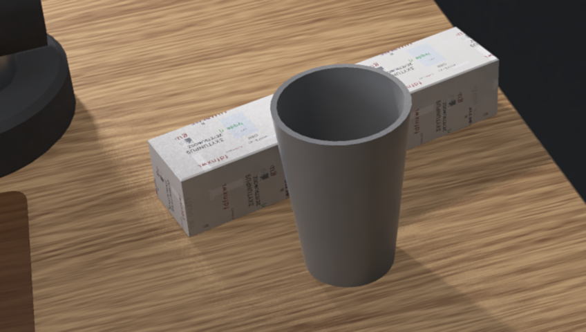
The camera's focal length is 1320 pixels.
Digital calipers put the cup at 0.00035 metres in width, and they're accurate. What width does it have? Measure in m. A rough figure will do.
About 0.06 metres, going by the photo. Is 0.00035 metres a typo?
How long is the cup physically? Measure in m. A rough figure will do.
0.11 metres
